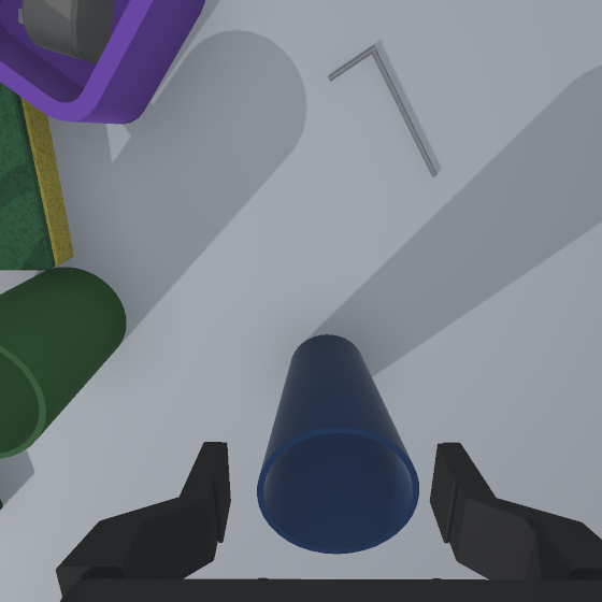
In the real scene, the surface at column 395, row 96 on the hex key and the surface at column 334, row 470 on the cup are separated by 20.8 centimetres, point to point.
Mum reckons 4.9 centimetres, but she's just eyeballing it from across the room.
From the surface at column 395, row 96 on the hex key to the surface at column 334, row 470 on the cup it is 20.8 centimetres.
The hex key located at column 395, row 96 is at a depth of 23.8 centimetres.
